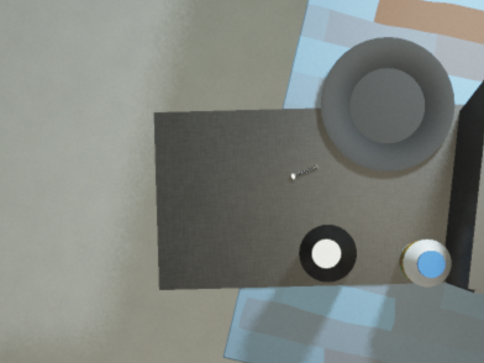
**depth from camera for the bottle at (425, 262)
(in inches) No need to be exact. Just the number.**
35

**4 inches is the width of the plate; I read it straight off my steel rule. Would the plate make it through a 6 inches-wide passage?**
yes

